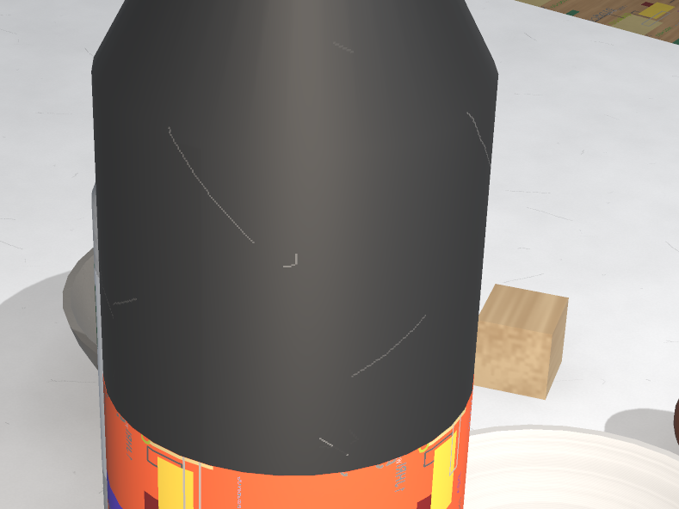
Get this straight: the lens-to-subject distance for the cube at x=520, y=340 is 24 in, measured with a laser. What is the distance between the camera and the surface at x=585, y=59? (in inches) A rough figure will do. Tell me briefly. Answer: 35 in.
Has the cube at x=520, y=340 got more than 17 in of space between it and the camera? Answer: Yes.
